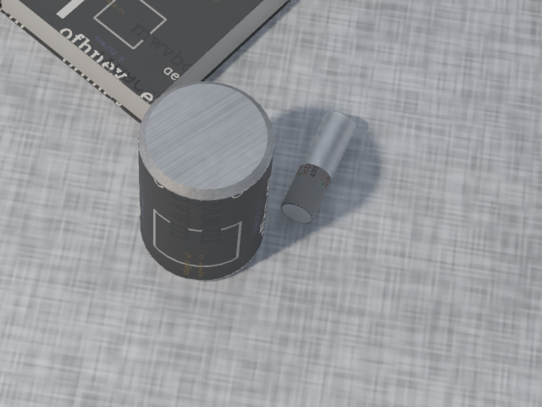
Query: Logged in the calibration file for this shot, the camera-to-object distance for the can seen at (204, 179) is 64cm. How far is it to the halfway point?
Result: 32cm.
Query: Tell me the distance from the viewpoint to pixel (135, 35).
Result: About 74cm.
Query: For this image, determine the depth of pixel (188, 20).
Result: About 74cm.
